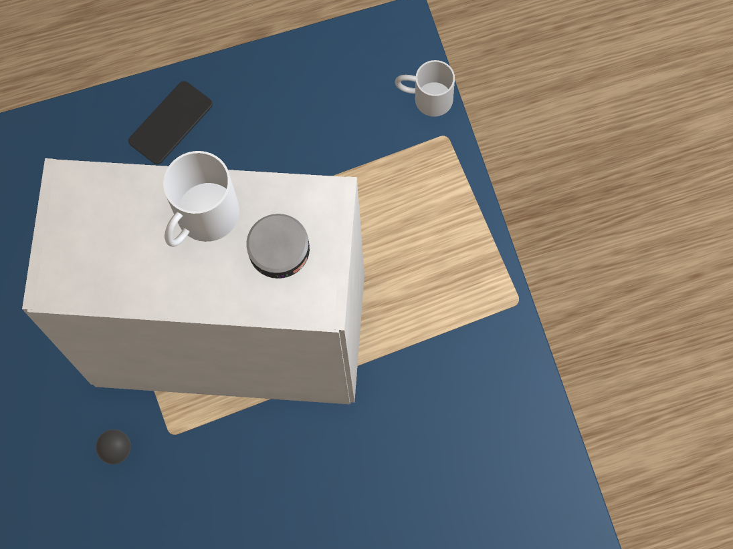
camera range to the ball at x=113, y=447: 2.3 metres
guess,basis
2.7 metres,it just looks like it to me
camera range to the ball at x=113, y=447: 2.3 metres
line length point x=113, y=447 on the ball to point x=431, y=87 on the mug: 0.8 metres
